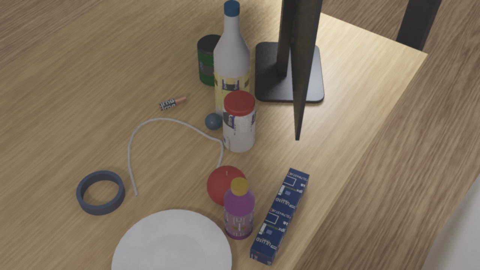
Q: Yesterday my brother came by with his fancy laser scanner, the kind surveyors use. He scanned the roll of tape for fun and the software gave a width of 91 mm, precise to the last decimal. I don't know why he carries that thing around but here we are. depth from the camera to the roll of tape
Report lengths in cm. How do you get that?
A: True size = 9.1 cm, as given
Opposite edges: (77, 200), (123, 185)
Size in the image = √((123 - 77)² + (200 - 185)²) = 48 px
Focal length ≈ 470 px
Depth = focal length · true size / size in the image = 470 · 9.1 / 48 = 89.1 cm
